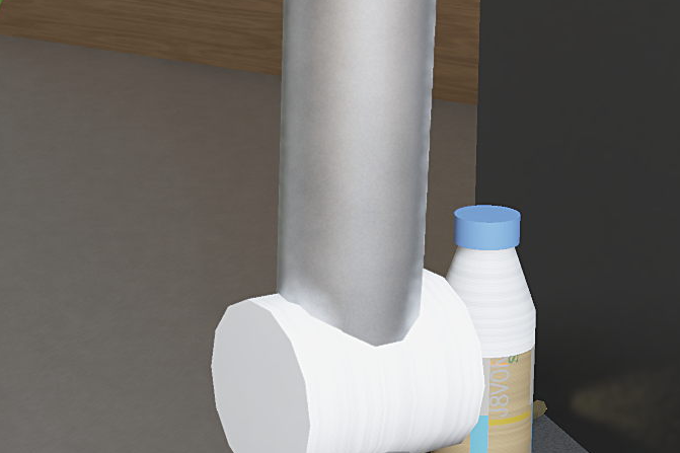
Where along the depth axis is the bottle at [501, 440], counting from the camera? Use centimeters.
93.6 centimetres
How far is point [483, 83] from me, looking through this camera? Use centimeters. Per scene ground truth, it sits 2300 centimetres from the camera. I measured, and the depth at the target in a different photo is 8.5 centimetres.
That 2300 centimetres doesn't fit this picture. I'd estimate 115.2 centimetres.
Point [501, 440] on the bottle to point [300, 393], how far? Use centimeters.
27.8 centimetres
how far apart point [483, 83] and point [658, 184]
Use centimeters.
22 centimetres
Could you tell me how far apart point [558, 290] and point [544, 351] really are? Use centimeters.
4.2 centimetres
